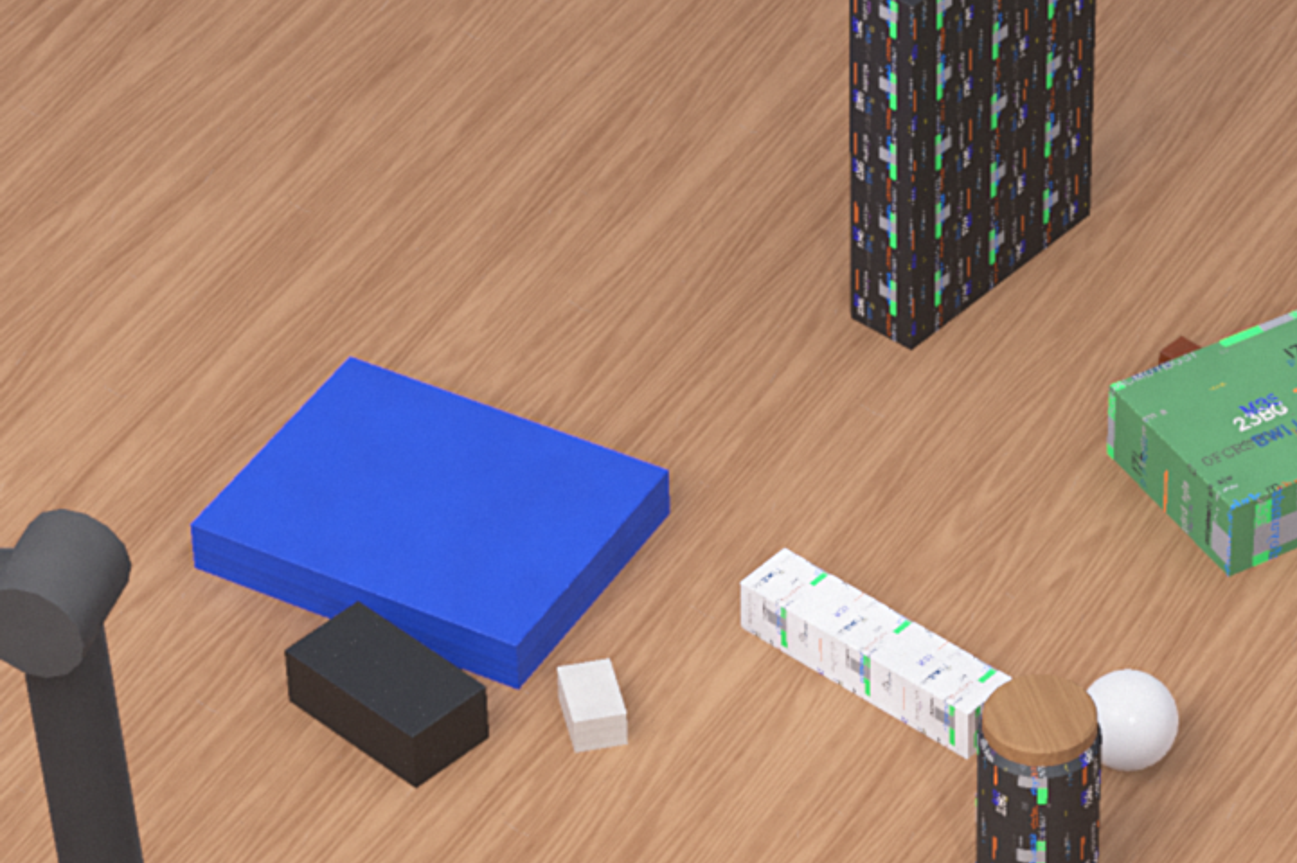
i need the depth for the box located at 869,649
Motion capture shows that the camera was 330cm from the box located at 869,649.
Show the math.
Depth = 330.0 cm (given)
No estimate is needed, so the answer is 330.0 cm.
